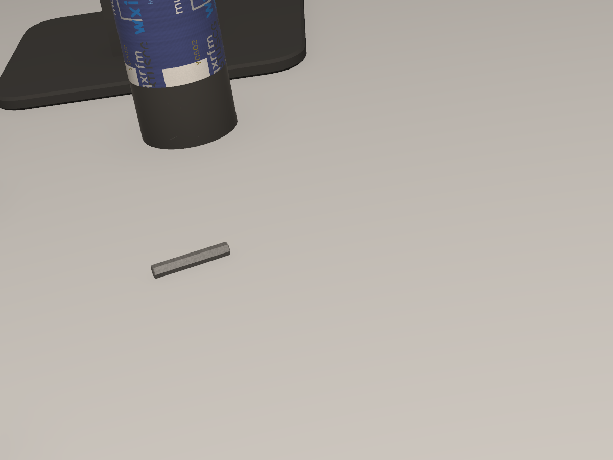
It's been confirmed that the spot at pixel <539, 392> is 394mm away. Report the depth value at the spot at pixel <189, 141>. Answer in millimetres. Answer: 606
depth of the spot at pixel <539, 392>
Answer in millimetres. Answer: 394
